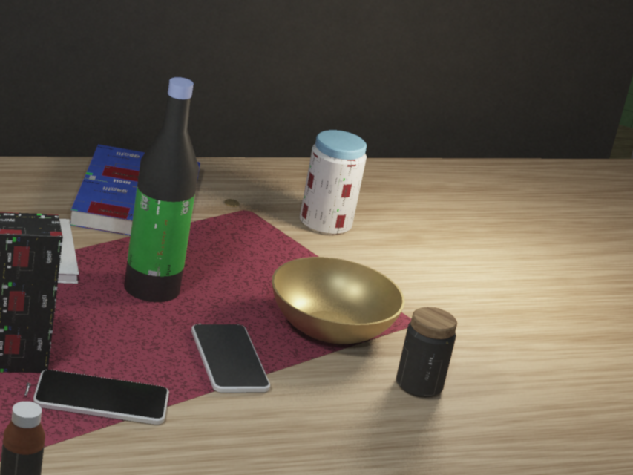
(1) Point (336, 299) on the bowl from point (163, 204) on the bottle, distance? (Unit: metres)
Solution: 0.29
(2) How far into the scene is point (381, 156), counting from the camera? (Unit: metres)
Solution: 2.77
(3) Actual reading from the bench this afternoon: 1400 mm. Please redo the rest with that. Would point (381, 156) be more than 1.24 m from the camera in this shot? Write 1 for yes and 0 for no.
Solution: 1
